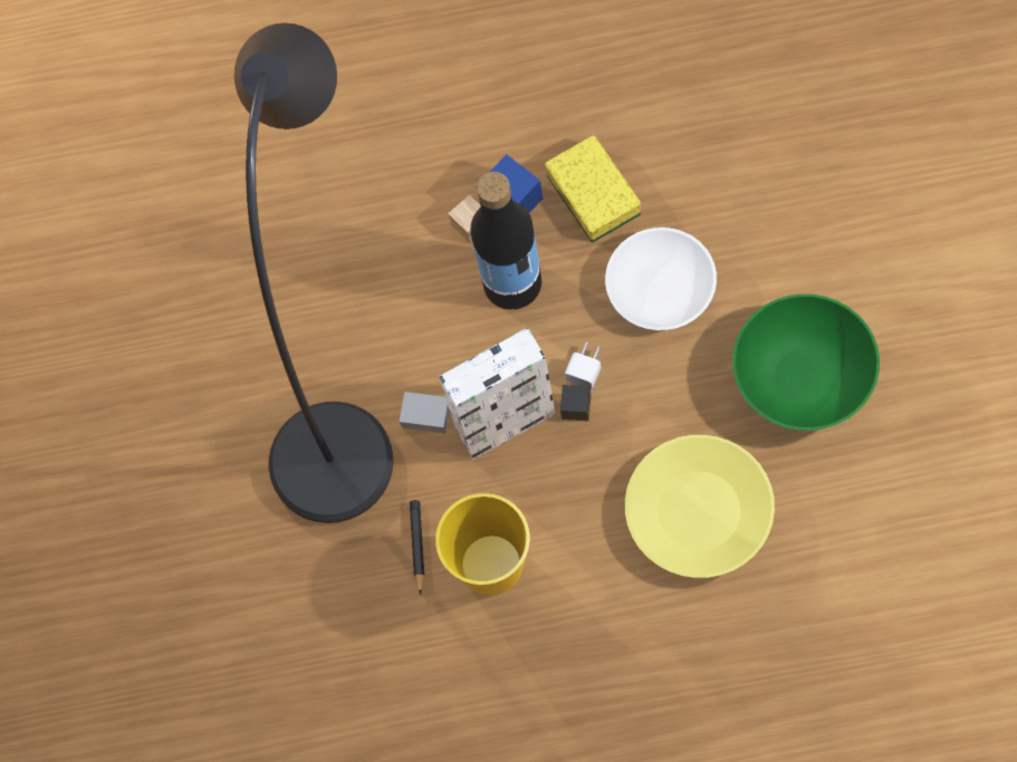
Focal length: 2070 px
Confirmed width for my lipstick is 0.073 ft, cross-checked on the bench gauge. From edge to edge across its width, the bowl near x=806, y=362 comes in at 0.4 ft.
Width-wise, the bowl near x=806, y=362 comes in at 0.4 ft.
